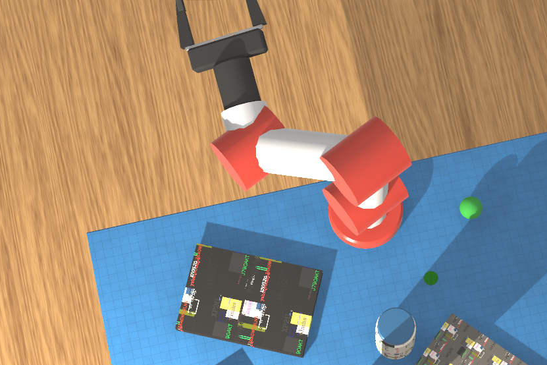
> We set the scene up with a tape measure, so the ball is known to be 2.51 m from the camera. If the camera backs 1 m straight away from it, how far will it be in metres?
3.51 m
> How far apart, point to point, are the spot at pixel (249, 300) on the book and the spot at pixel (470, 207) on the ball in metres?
0.35 m
